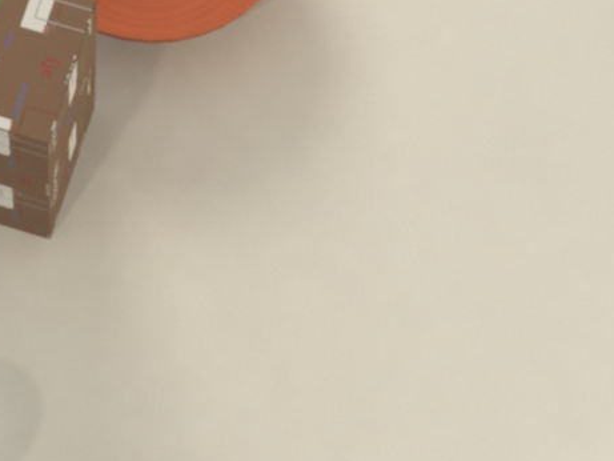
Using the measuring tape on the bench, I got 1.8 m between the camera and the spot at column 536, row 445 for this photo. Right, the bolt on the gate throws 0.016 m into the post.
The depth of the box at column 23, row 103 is 1.64 m.
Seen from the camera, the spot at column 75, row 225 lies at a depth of 1.82 m.
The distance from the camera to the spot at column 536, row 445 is 1.8 m.
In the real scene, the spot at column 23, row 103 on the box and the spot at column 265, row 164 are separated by 0.26 m, point to point.
